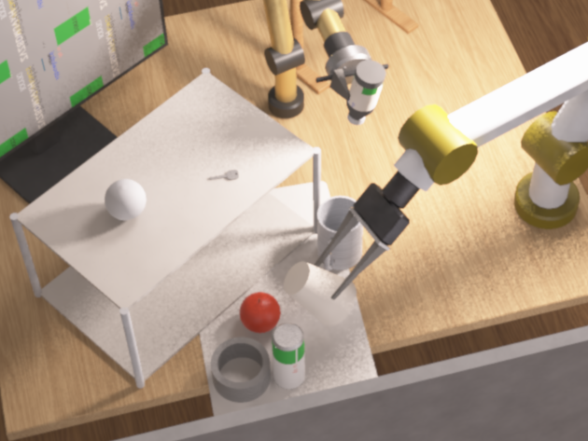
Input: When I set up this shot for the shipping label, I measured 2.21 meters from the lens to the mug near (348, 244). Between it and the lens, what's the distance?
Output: 2.21 meters
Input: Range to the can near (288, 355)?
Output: About 2.04 meters
